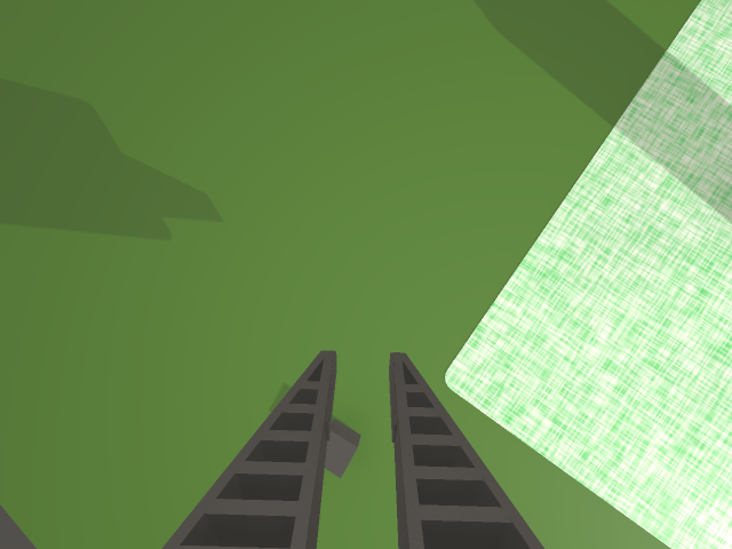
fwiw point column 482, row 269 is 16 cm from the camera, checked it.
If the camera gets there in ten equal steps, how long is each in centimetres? 1.6
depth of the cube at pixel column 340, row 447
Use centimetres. 14.3
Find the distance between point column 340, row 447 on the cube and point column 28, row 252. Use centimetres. 18.6
